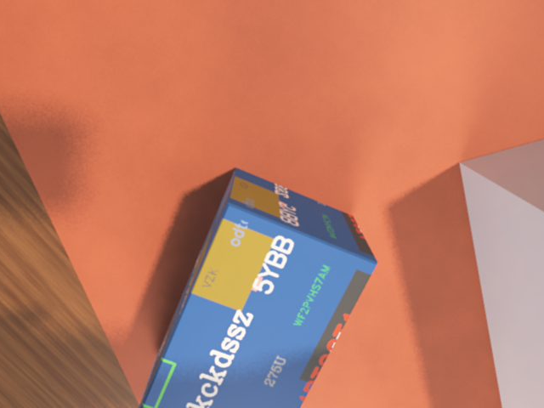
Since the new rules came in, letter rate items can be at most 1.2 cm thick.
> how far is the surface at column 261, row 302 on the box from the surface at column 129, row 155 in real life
About 9 cm.
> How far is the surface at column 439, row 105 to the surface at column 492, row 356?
About 14 cm.
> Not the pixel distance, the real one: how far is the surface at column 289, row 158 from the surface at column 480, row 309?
About 13 cm.
